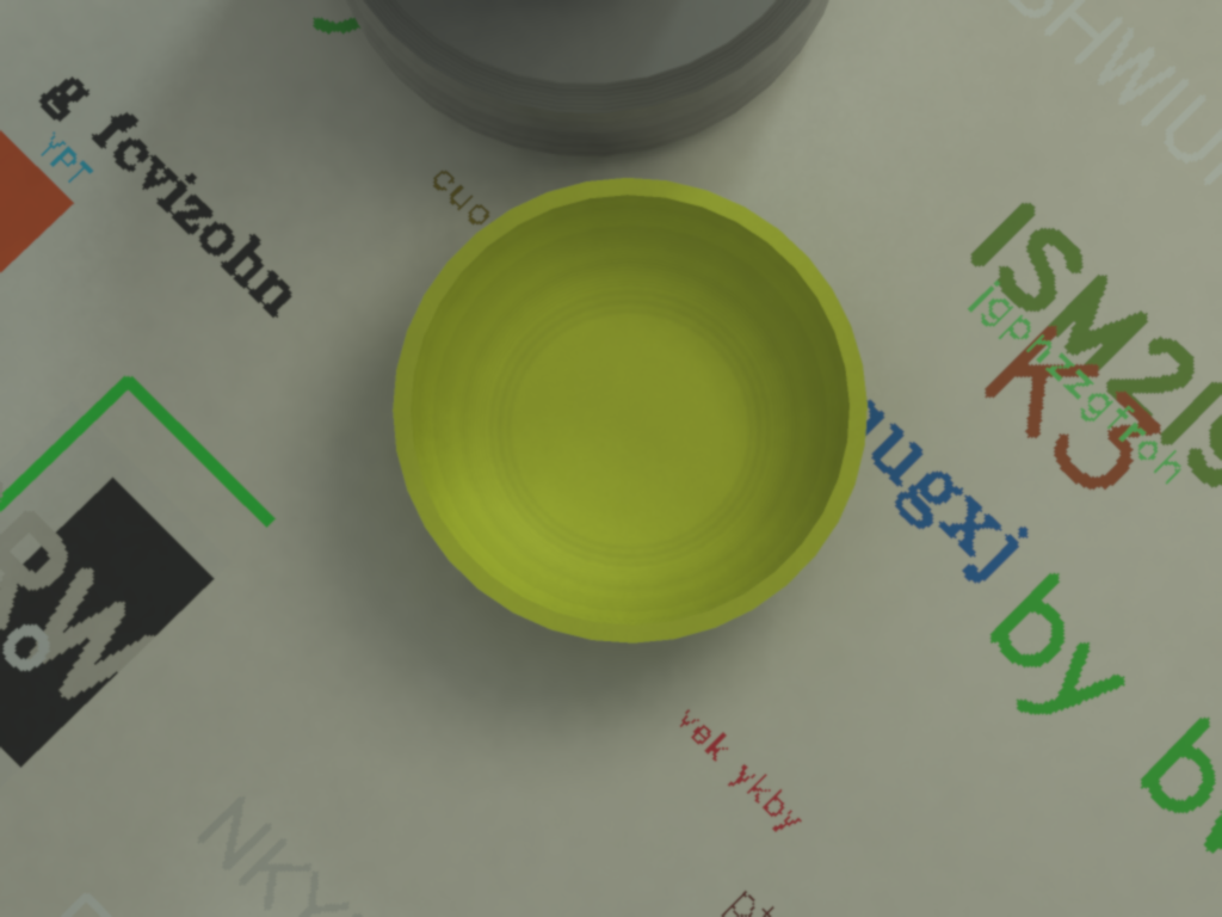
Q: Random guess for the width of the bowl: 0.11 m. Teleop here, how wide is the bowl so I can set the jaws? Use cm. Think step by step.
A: Distance from the camera ≈ 63.4 cm
Edge pixels: (465, 575), (795, 245)
Span in the image = √((795 - 465)² + (575 - 245)²) = 467 px
Focal length ≈ 3790 px
Real span = distance from the camera × span in the image / focal length = 63.4 × 467 / 3790 = 7.8 cm
